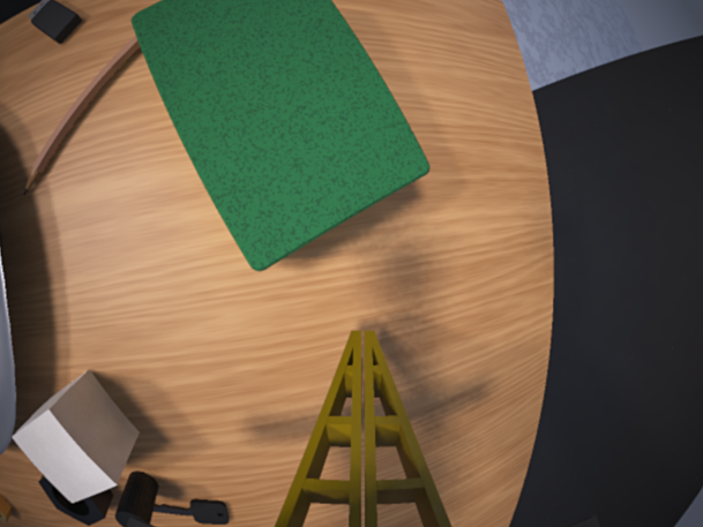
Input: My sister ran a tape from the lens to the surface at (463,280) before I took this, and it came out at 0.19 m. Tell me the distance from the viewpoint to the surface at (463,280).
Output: I'll go with the given 0.19 m.
